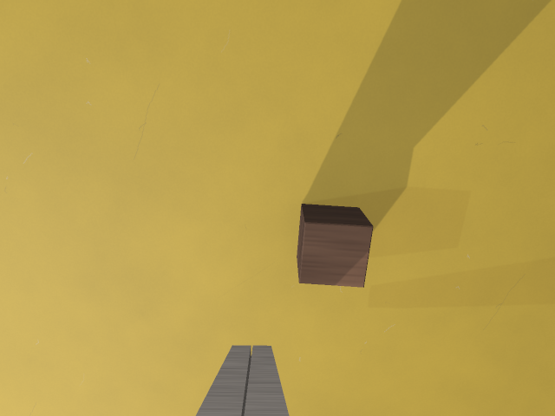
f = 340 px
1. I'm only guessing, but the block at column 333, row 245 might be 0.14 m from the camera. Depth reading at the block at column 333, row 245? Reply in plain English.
The block at column 333, row 245 is at a depth of 0.134 m.
